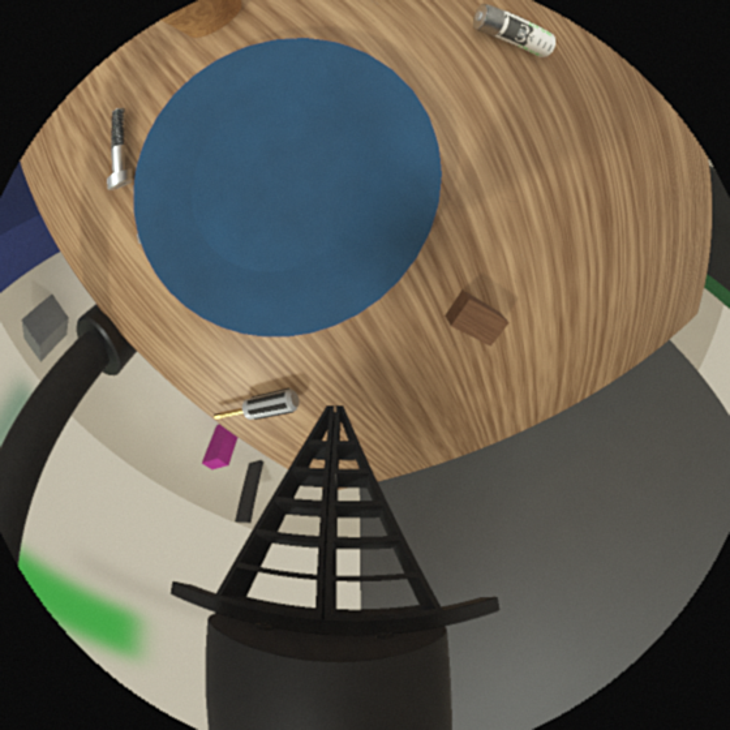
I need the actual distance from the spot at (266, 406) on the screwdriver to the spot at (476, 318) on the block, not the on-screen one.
Roughly 199 mm.
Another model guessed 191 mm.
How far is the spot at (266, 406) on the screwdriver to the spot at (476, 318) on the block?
Roughly 199 mm.
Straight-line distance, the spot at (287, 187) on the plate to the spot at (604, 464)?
Roughly 561 mm.
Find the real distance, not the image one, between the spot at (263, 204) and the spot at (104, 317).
Roughly 232 mm.
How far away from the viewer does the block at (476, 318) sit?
Roughly 170 mm.
